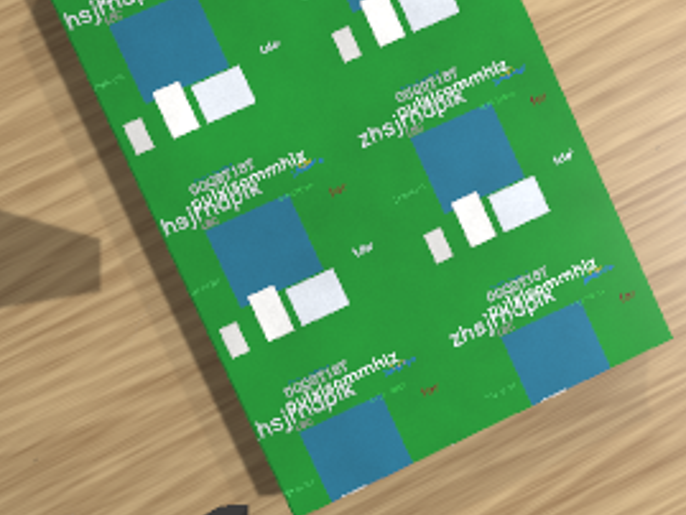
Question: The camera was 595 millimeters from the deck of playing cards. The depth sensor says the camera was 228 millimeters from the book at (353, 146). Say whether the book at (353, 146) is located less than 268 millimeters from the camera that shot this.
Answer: yep

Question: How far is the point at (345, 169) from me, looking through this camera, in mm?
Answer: That's 229 millimeters.

